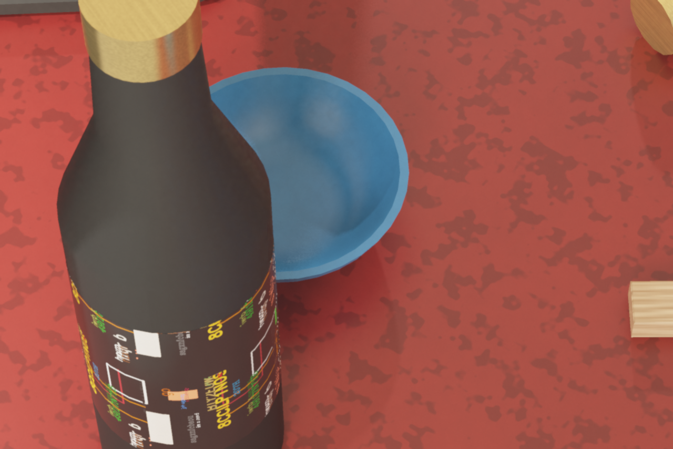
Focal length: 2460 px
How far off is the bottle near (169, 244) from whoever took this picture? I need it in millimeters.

Roughly 662 mm.

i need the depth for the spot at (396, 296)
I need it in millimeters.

Roughly 831 mm.

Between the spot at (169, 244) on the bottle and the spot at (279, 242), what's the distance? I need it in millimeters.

Roughly 178 mm.

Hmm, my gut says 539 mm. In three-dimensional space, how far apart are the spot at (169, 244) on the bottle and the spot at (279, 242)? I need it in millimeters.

Roughly 178 mm.

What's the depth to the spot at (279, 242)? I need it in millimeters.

Roughly 838 mm.

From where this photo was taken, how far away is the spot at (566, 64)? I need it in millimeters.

Roughly 883 mm.

